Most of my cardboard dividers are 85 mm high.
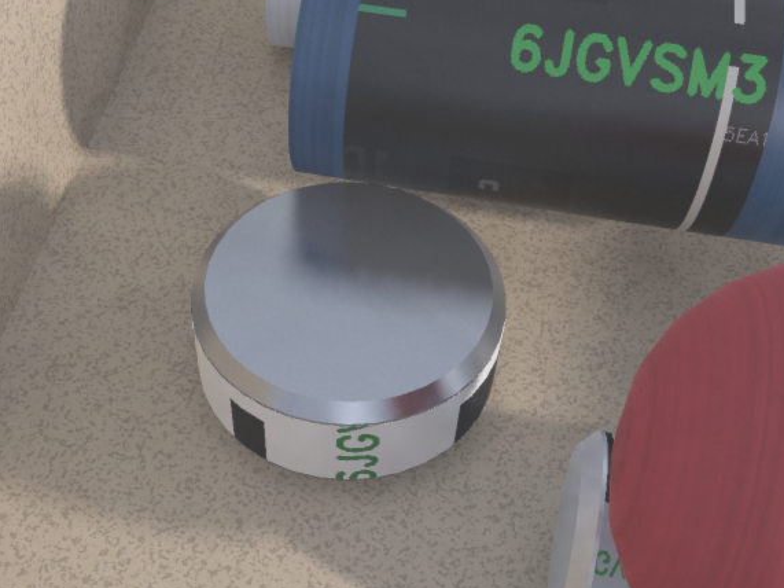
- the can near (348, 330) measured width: 81 mm
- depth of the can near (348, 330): 303 mm
